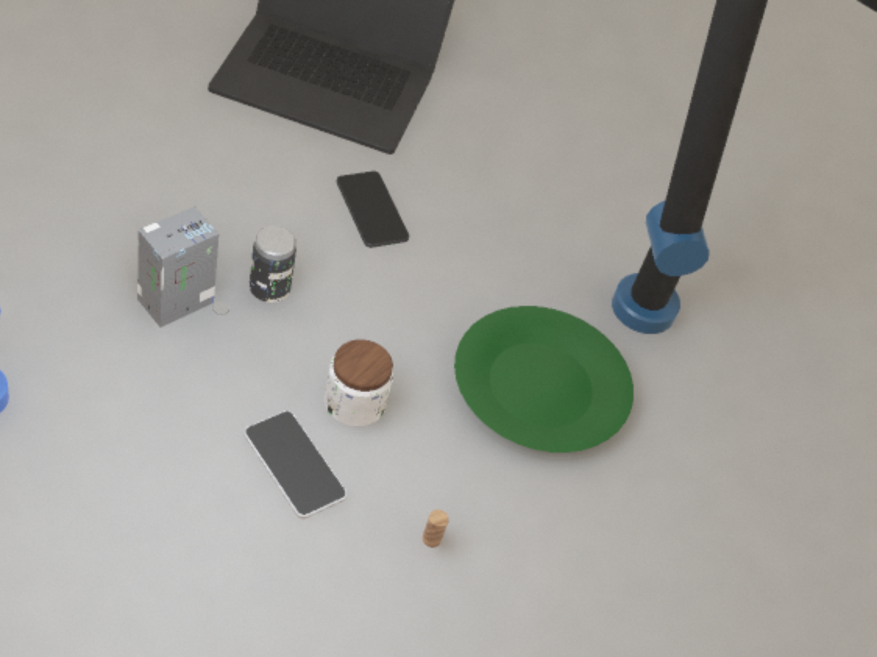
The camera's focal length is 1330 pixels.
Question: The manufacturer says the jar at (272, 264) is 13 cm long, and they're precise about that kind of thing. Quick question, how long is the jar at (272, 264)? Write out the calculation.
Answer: Physical size = 13.0 cm (your figure)
So the length is 13.0 cm.
